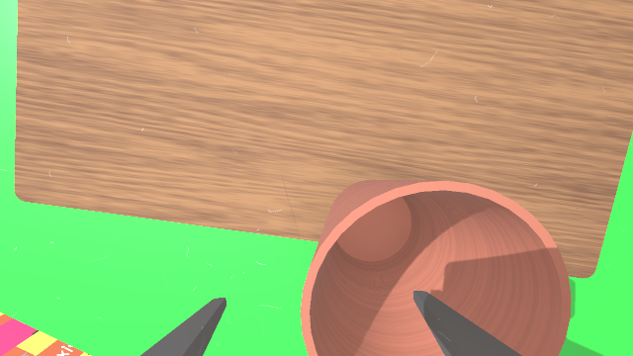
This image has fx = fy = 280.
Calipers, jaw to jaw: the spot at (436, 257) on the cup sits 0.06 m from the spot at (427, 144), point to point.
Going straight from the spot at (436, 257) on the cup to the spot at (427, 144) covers 0.06 m.
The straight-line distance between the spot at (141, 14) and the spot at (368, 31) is 0.118 m.
